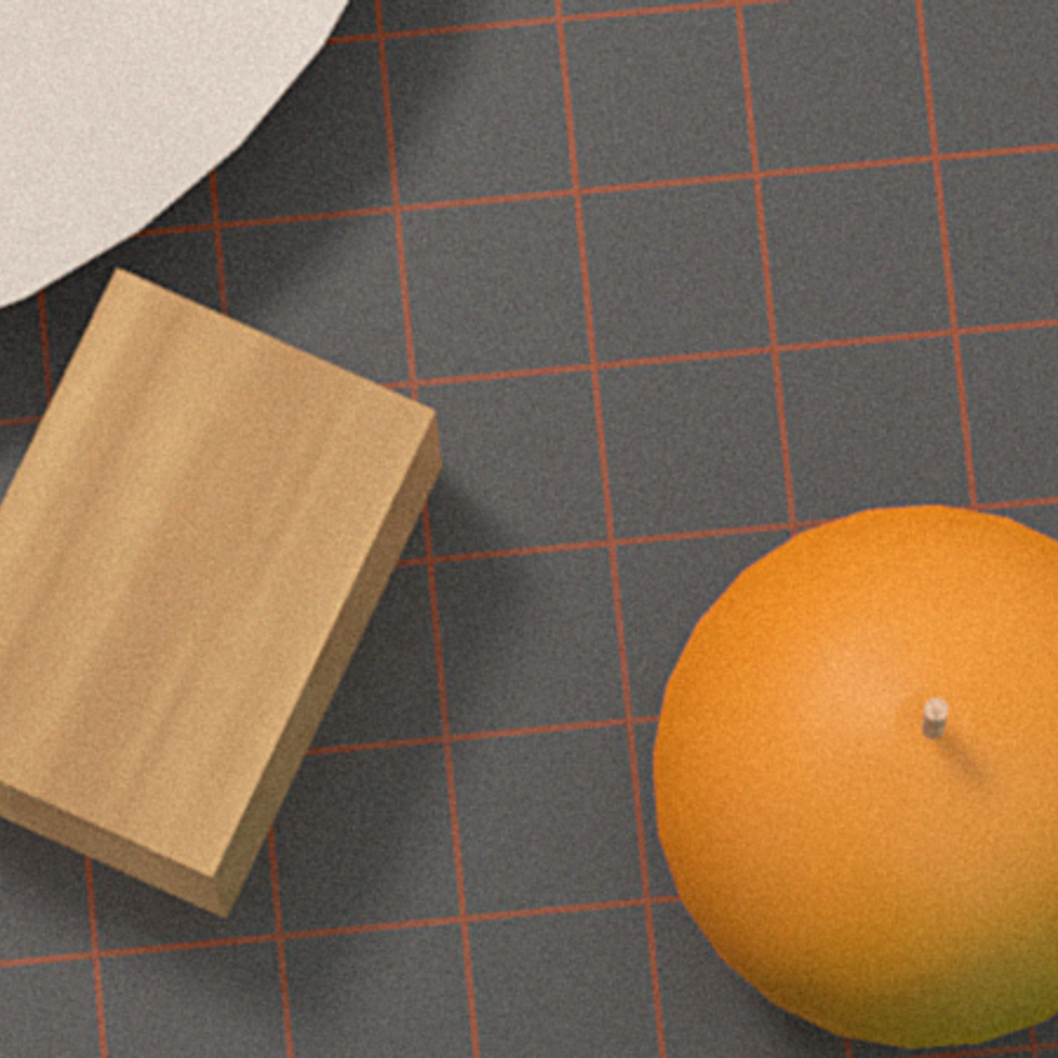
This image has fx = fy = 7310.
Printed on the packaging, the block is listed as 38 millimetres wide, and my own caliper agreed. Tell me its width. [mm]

38 millimetres

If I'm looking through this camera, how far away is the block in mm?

705 millimetres

